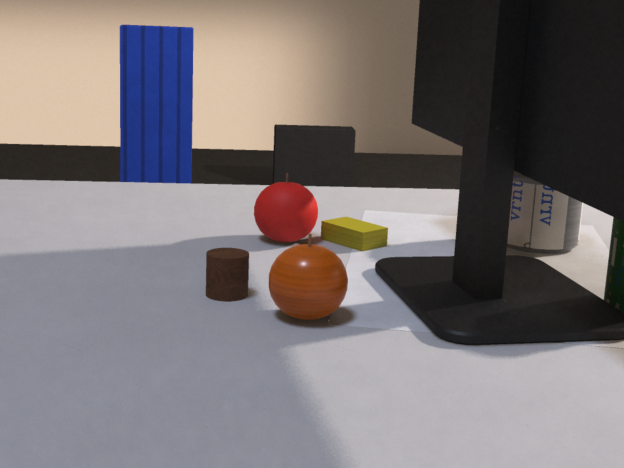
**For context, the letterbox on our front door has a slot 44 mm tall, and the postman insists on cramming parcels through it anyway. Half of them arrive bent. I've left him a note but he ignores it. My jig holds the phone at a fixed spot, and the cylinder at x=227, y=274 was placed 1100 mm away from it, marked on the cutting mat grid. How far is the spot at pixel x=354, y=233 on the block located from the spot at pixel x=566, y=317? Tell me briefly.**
369 mm

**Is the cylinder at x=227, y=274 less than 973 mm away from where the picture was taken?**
no

